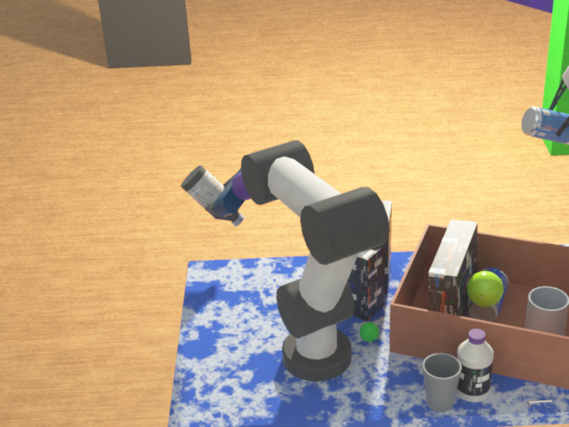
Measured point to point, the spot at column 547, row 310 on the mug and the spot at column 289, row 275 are 0.59 m apart.
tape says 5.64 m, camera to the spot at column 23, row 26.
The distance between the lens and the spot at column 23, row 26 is 5.64 m.
